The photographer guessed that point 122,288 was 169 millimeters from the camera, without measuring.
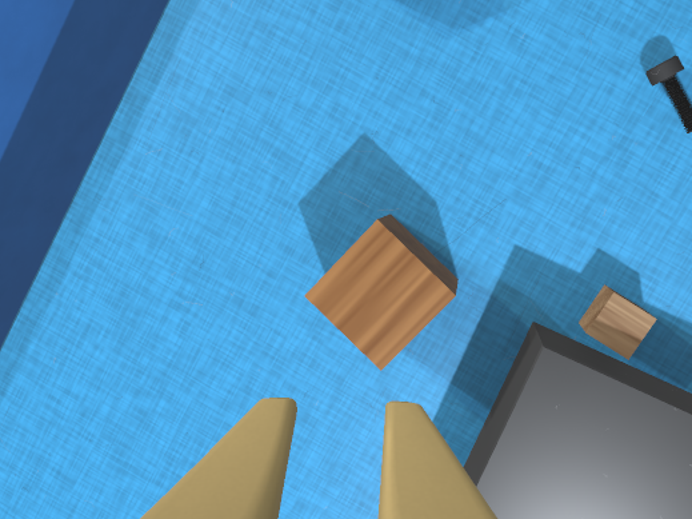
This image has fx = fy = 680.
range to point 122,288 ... 361 millimeters
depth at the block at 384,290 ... 288 millimeters
